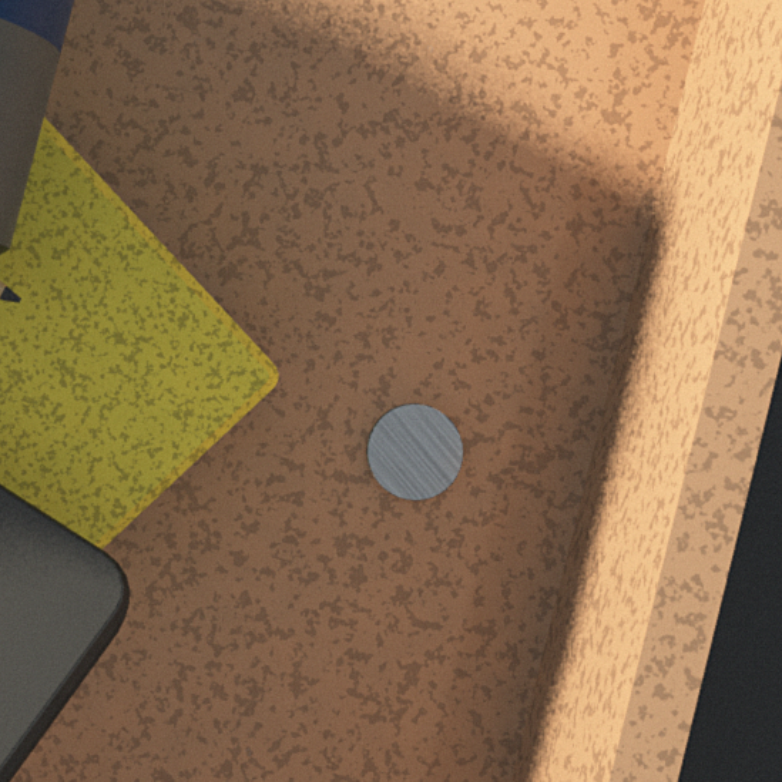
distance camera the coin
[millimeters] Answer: Its depth is about 434 millimeters.
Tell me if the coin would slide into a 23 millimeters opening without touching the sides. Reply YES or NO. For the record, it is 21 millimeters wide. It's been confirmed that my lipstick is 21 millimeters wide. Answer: YES.
